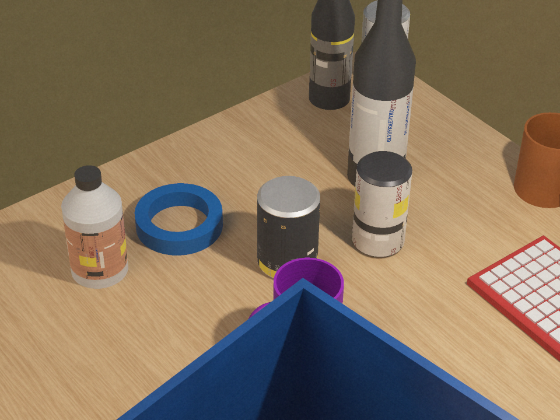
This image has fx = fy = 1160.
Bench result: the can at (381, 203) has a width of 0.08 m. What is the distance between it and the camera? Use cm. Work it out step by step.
Actual size = 8.0 cm (given)
Endpoints: (354, 202), (407, 206)
Apparent size = sqrt((407 - 354)^2 + (206 - 202)^2) = 53 px
Depth = focal length * actual size / apparent size = 1160 * 8.0 / 53 = 175.1 cm
